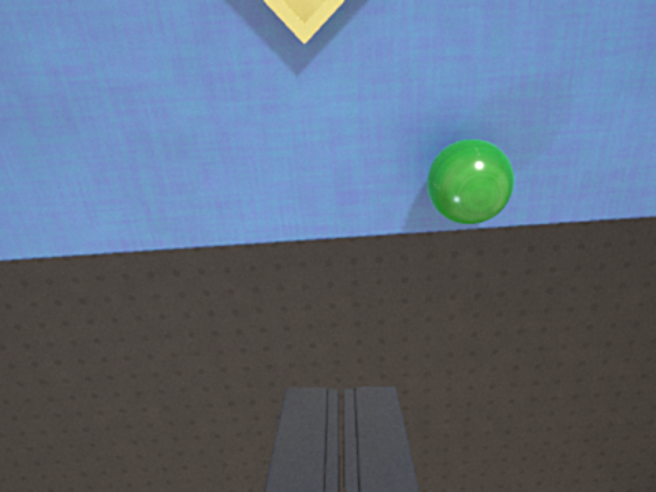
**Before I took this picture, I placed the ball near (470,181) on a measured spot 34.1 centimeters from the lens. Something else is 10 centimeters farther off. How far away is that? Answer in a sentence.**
Going by the figure you gave, it's 44.1 centimeters.

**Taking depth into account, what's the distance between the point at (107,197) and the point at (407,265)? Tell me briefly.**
Straight line: 100 centimeters.

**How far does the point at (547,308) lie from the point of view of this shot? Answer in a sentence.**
The camera is 138.4 centimeters from the point at (547,308).

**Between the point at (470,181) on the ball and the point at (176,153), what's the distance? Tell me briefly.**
23.5 centimeters

